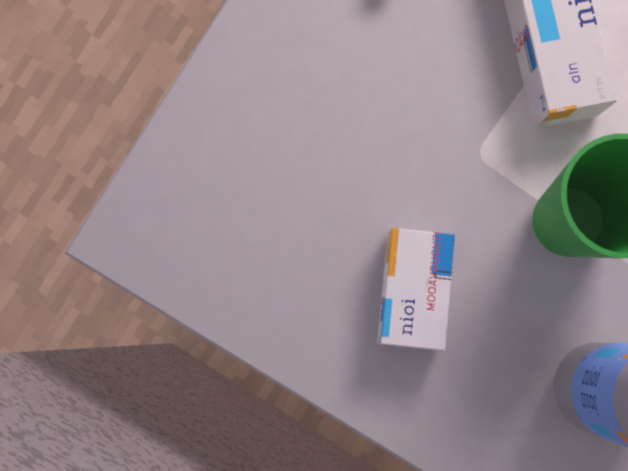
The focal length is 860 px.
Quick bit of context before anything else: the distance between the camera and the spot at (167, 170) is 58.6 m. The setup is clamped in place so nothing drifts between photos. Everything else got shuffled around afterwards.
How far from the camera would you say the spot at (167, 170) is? 58.6 m can't be right. It looks like about 58.6 cm.
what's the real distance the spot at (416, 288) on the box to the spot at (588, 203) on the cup 13.6 cm
